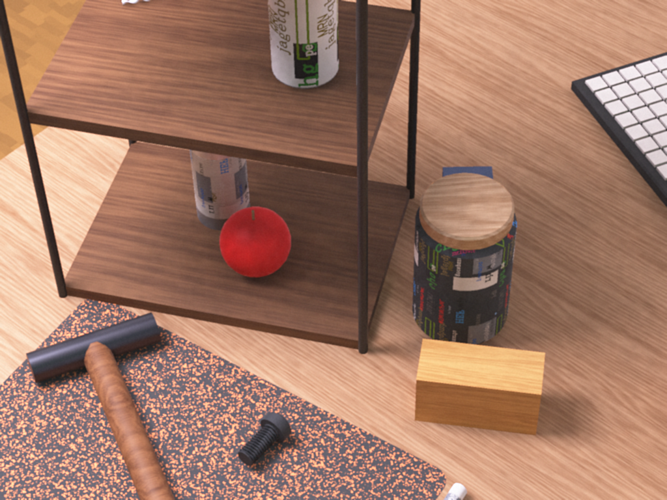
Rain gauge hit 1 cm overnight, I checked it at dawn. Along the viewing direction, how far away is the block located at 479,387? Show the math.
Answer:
True size ≈ 9.9 cm
Opposite edges: (416, 379), (541, 394)
Size in the image = sqrt((541 - 416)^2 + (394 - 379)^2) = 126 px
Focal length ≈ 1540 px
Depth = focal length * true size / size in the image = 1540 * 9.9 / 126 = 121.0 cm
